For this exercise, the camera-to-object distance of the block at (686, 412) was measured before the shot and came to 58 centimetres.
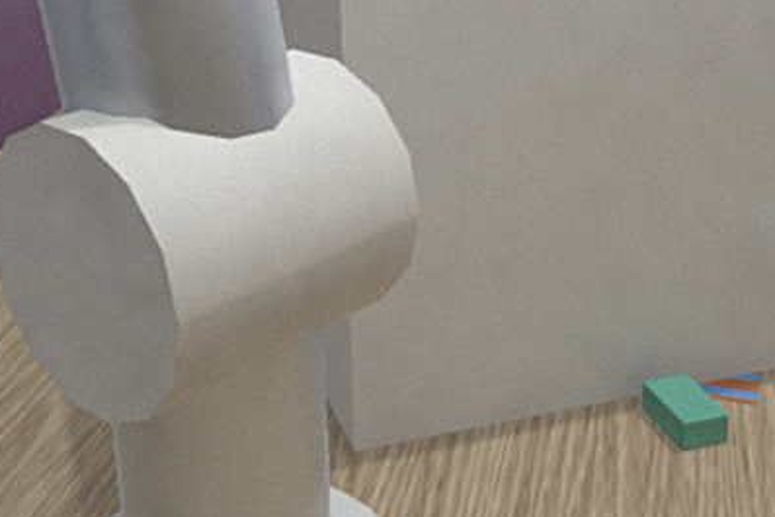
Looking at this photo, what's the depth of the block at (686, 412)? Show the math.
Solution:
Distance from the camera = 58.0 cm (your figure)
There's nothing to calculate: the depth is 58.0 cm.
